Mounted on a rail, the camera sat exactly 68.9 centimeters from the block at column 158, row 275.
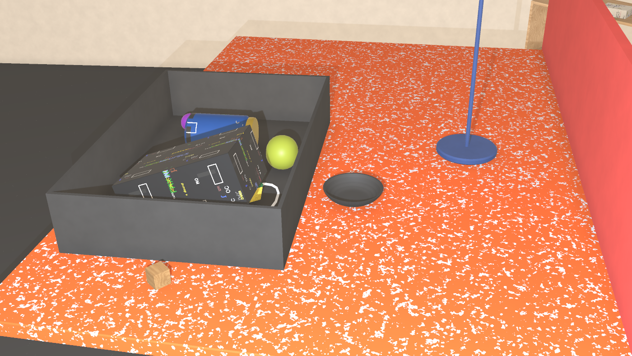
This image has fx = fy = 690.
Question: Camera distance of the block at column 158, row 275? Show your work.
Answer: Depth ≈ 68.9 cm (as stated)
Answer: 68.9 cm
